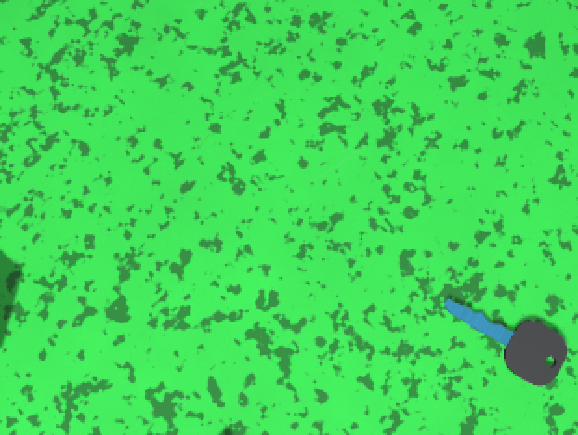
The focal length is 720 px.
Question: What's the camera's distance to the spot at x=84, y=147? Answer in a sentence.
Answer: The spot at x=84, y=147 sits 29.5 centimeters from the camera.

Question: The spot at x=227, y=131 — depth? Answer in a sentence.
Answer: The depth at the spot at x=227, y=131 is 29 centimeters.

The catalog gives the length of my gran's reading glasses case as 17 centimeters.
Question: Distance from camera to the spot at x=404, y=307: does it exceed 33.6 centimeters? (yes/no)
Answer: no

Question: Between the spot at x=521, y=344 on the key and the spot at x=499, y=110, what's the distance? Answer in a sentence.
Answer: The vector from the spot at x=521, y=344 on the key to the spot at x=499, y=110 has a length of 9.3 centimeters.

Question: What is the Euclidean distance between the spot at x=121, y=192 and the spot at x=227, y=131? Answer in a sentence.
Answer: Between the spot at x=121, y=192 and the spot at x=227, y=131, the distance is 4.7 centimeters.

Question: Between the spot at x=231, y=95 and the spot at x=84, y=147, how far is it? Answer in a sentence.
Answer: The vector from the spot at x=84, y=147 to the spot at x=231, y=95 has a length of 6 centimeters.

